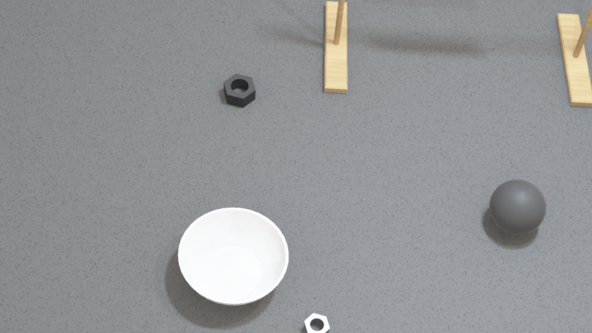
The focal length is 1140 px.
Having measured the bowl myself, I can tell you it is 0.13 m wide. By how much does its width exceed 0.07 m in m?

That comes to 0.06 m.

